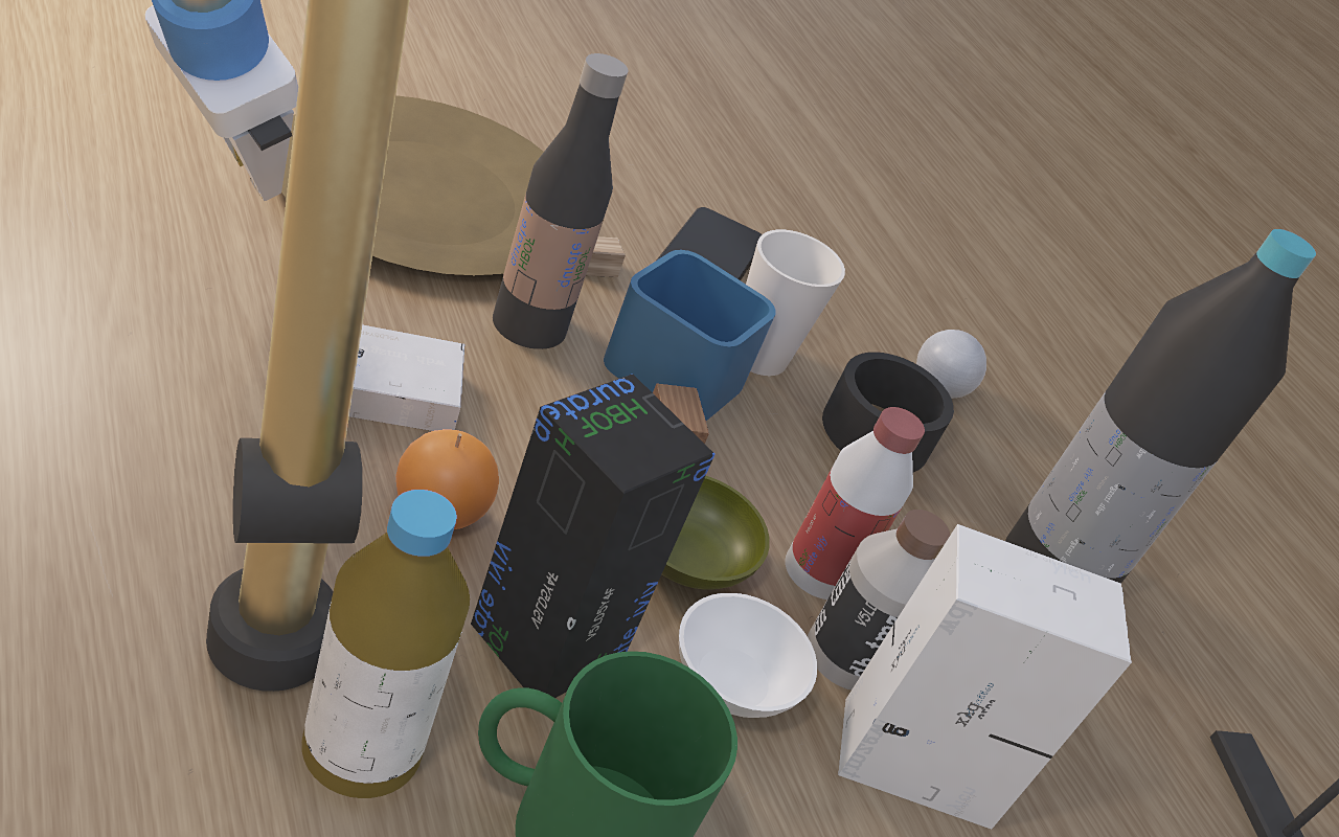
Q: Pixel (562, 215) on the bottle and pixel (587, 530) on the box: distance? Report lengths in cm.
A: 32.6 cm
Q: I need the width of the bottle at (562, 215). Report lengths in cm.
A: 5.8 cm
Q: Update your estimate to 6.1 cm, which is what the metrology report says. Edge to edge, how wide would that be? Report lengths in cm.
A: 6.1 cm
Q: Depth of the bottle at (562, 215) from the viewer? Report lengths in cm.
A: 100.7 cm
